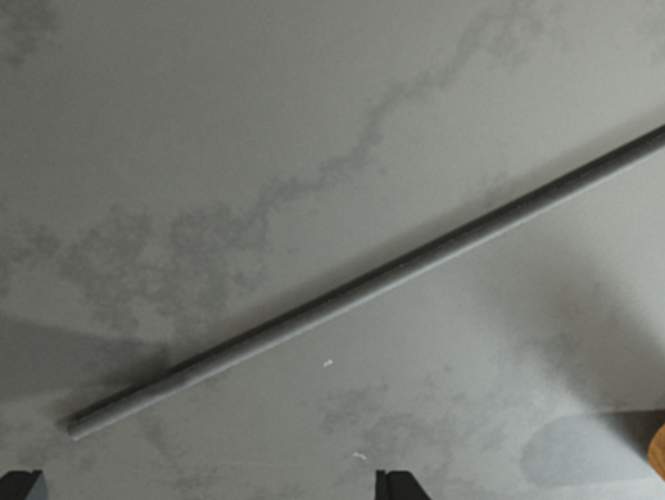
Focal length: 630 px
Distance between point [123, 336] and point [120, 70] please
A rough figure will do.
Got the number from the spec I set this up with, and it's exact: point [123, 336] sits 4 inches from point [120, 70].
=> 4 inches
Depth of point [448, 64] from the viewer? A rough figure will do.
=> 9 inches
